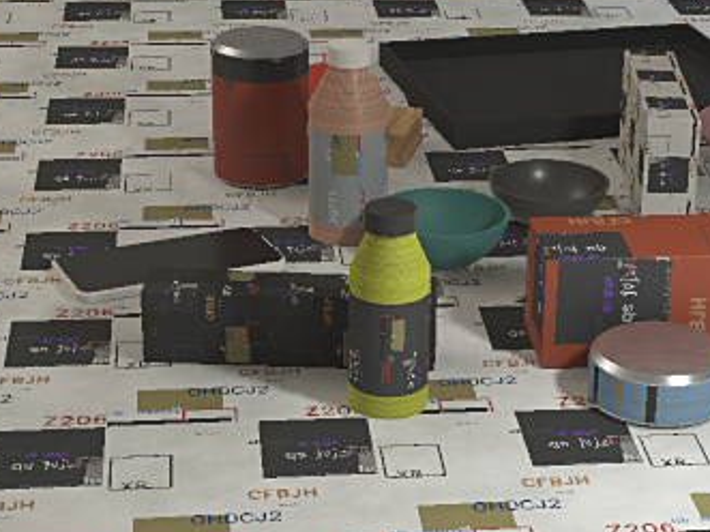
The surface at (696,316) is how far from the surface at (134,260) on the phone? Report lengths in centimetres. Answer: 39.2 cm
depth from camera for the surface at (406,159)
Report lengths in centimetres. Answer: 156.6 cm
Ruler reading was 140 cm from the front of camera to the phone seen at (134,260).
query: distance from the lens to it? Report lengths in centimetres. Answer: 140 cm
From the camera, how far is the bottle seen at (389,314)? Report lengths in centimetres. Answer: 116.9 cm
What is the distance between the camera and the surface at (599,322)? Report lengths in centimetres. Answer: 125 cm
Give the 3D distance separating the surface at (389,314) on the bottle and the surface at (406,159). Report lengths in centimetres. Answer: 45.2 cm
